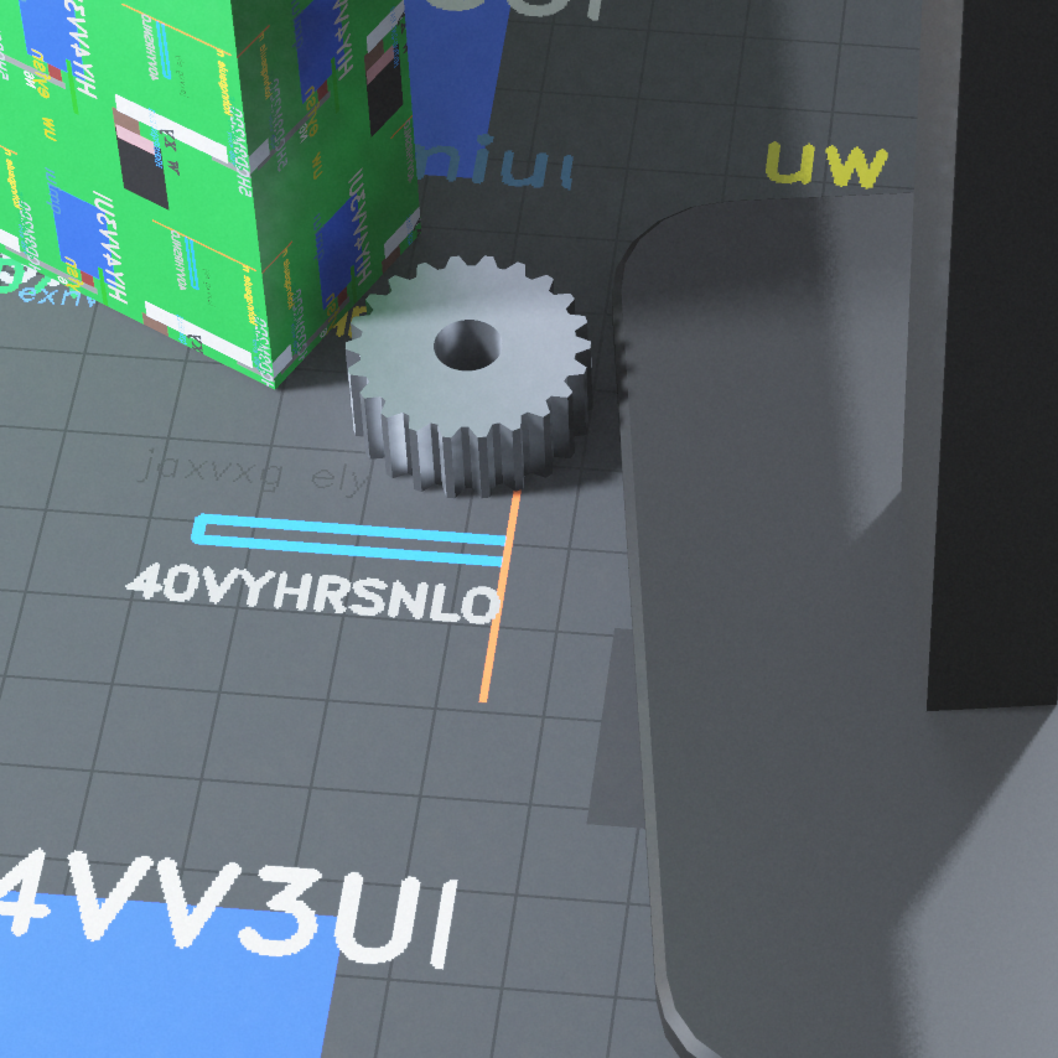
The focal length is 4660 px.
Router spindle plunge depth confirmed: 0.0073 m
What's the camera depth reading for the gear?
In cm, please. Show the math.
Real span ≈ 4.8 cm
Endpoints: (348, 381), (590, 372)
Apparent span = √((590 - 348)² + (381 - 372)²) = 242 px
Depth = focal length × real span / apparent span = 4660 × 4.8 / 242 = 92.4 cm
